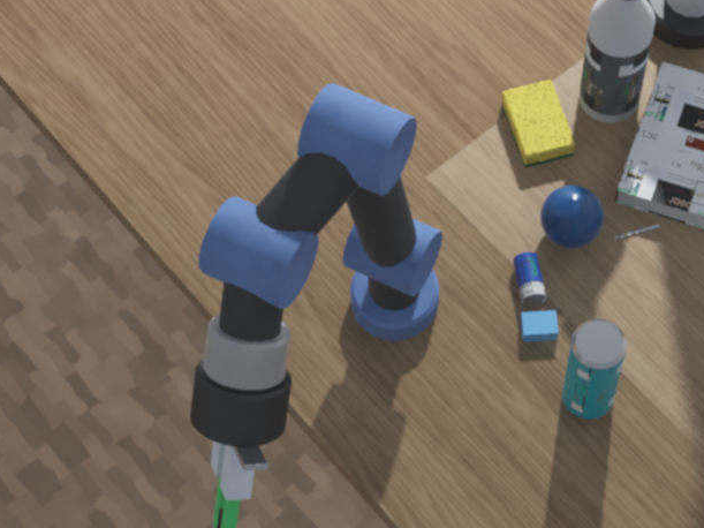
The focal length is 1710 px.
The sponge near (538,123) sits 1.87 m from the camera.
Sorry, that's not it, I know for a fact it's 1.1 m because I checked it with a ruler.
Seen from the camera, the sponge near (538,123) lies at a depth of 1.1 m.
